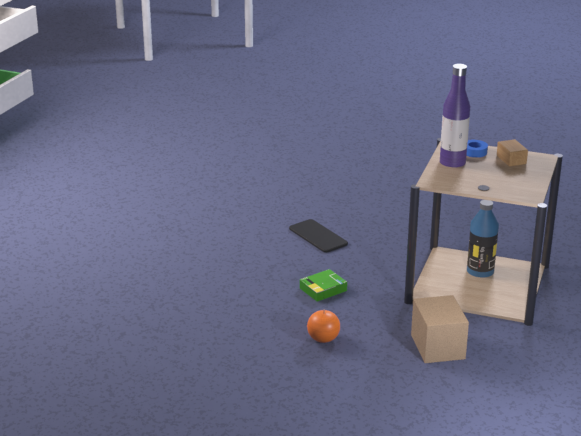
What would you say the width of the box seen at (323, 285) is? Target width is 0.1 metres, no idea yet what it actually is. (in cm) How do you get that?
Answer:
Depth: about 269.3 cm
Edge pixels: (304, 291), (342, 278)
Size in pixels = sqrt((342 - 304)^2 + (291 - 278)^2) = 40 px
Focal length: about 1150 px
True size = depth * size in pixels / focal length = 269.3 * 40 / 1150 = 9.4 cm
